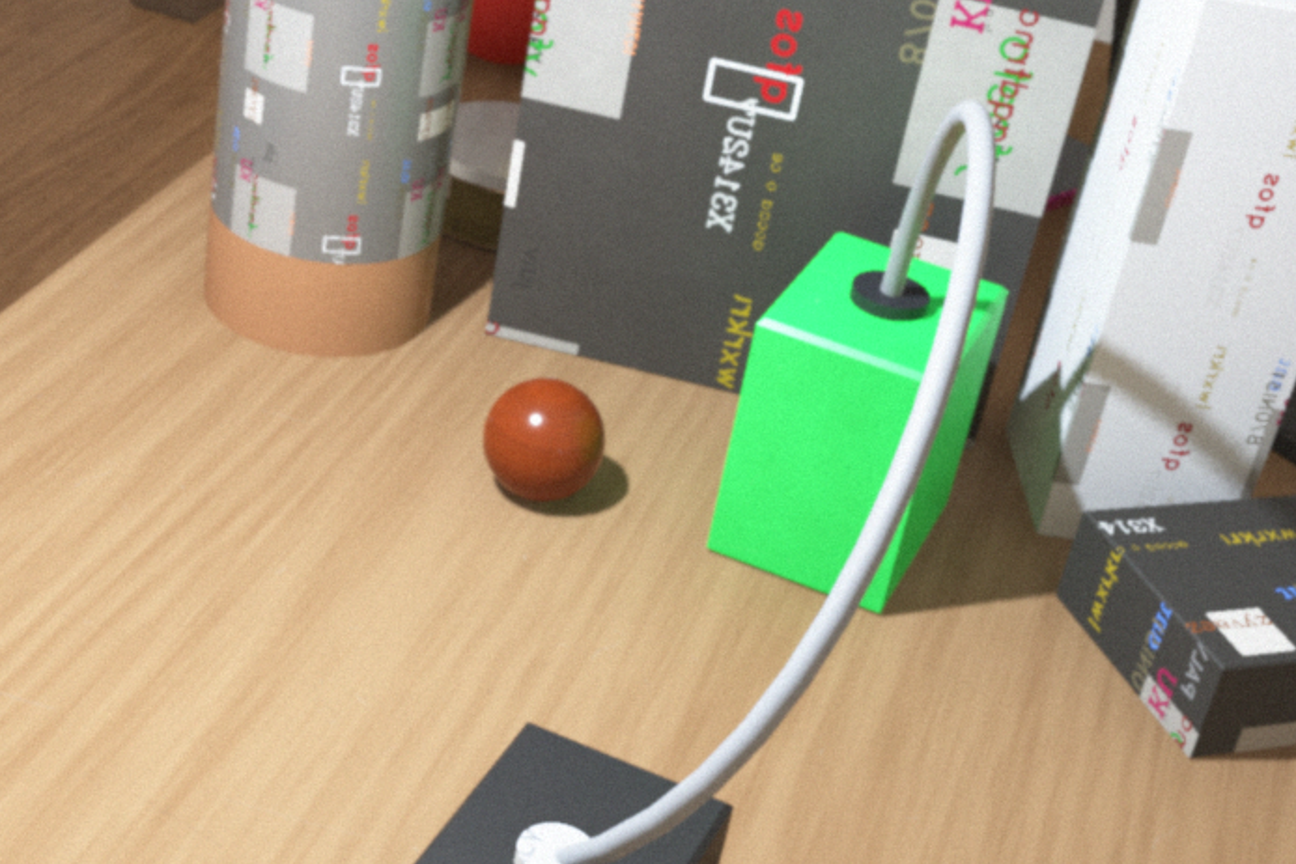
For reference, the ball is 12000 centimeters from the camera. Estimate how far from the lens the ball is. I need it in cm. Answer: Roughly 77.7 centimeters. The 12000 centimeters figure must have the wrong number or unit.
